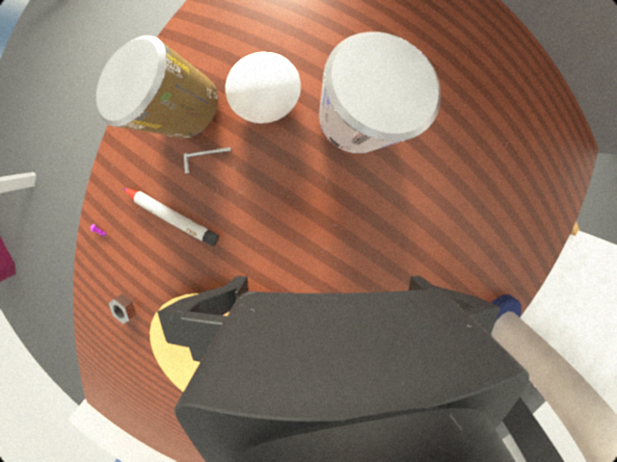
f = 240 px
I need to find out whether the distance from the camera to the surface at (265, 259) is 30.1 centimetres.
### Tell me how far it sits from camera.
25.7 centimetres

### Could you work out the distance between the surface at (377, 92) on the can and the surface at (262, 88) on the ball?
8.9 centimetres

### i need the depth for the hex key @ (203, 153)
22.5 centimetres

